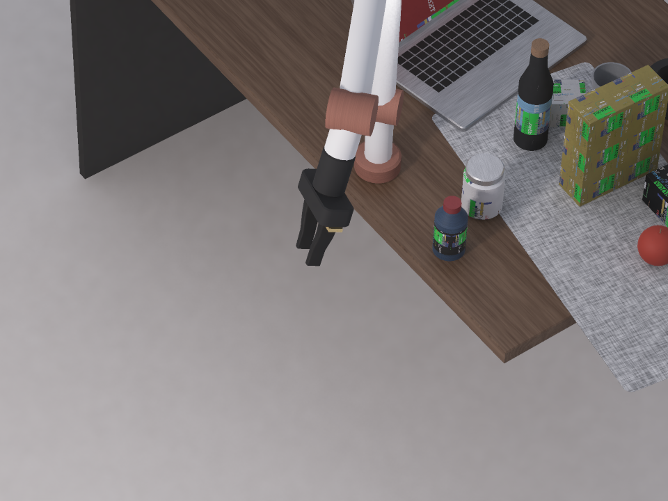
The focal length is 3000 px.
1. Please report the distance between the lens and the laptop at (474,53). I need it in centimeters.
538 cm
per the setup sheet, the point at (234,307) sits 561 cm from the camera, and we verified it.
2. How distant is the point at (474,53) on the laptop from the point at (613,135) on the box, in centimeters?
39 cm
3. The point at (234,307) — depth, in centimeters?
561 cm
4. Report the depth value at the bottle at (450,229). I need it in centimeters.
472 cm
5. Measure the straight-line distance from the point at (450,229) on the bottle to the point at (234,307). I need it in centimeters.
97 cm
